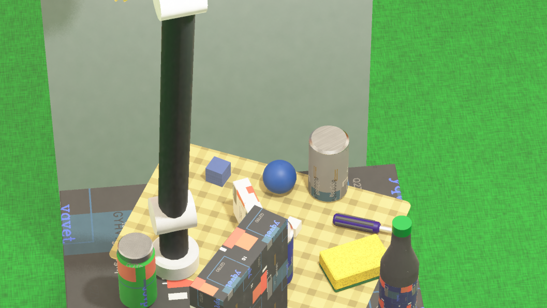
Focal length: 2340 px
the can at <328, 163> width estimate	0.06 m
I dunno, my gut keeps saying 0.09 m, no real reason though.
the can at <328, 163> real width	0.06 m
